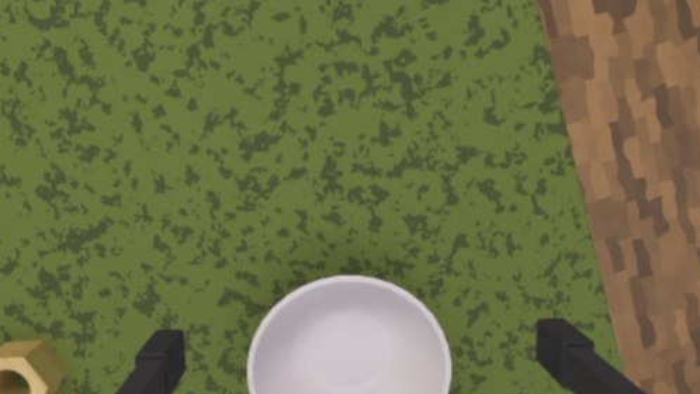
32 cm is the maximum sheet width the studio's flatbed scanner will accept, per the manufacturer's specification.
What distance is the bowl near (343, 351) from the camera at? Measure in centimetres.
I'd say 28.7 centimeters.

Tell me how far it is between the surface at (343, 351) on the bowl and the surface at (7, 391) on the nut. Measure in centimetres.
About 20 centimeters apart.

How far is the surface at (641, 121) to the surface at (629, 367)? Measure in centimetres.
About 49.8 centimeters.

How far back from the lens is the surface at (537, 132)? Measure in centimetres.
27.5 centimeters from the camera.

